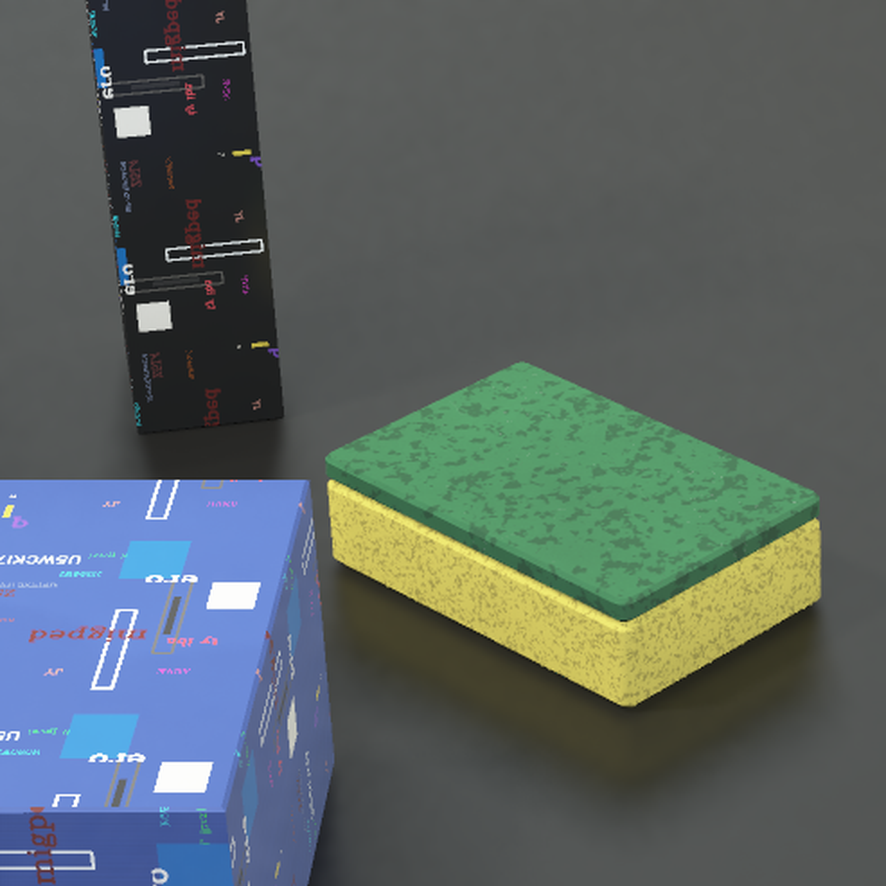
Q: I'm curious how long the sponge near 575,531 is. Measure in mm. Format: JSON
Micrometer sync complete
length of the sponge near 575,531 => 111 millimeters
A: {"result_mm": 111}
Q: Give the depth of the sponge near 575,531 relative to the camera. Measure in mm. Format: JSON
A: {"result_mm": 870}
